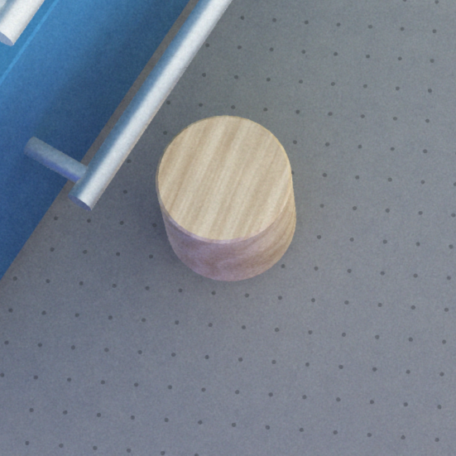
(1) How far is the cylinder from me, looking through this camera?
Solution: ~1077 mm.
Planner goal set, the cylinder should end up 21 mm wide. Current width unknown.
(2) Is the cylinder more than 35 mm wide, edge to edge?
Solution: Yes.
